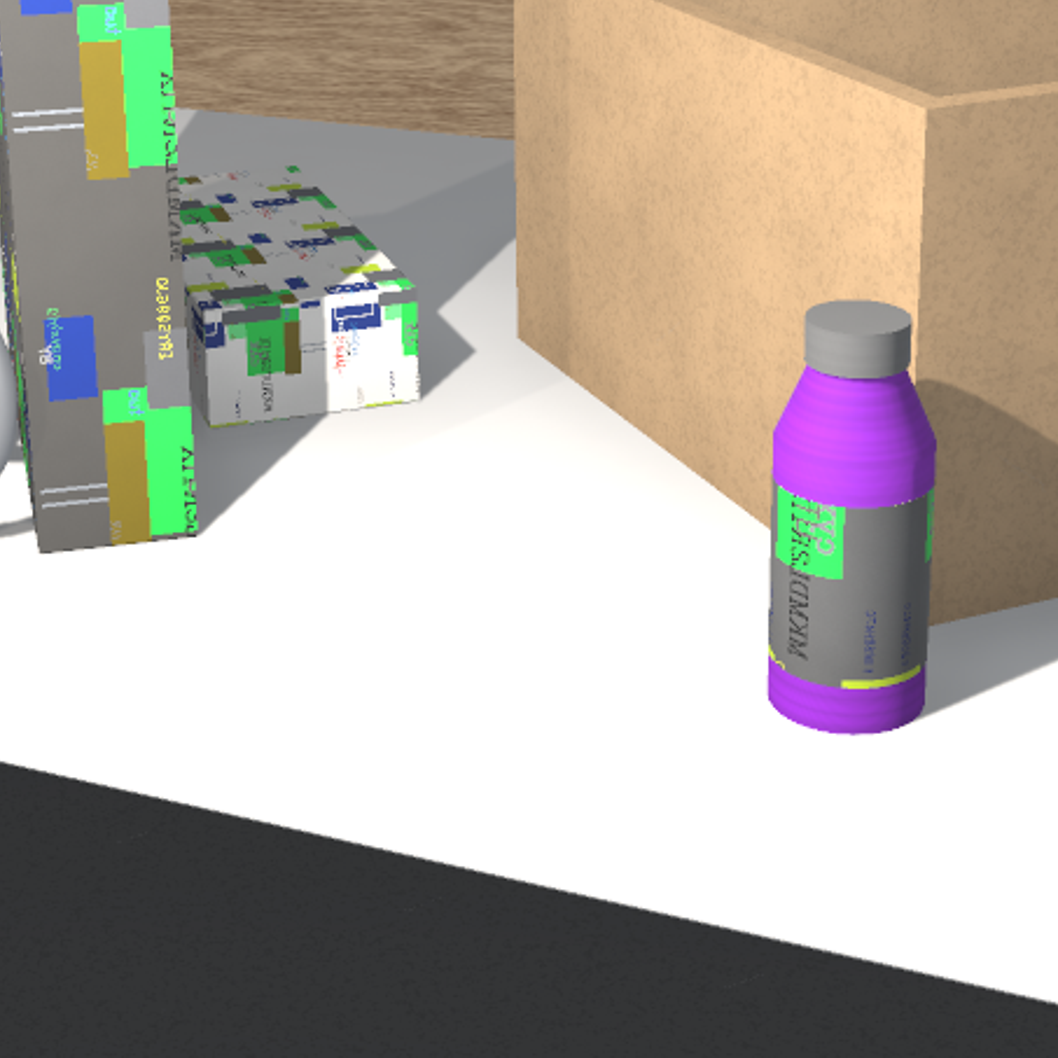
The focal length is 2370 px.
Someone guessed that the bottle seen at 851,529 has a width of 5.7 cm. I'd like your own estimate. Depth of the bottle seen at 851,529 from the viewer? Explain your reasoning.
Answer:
True size ~ 4.5 cm
Opposite edges: (773, 514), (934, 520)
Size in pixels = sqrt((934 - 773)**2 + (520 - 514)**2) = 161 px
Distance = focal length * true size / size in pixels = 2370 * 4.5 / 161 = 66.2 cm
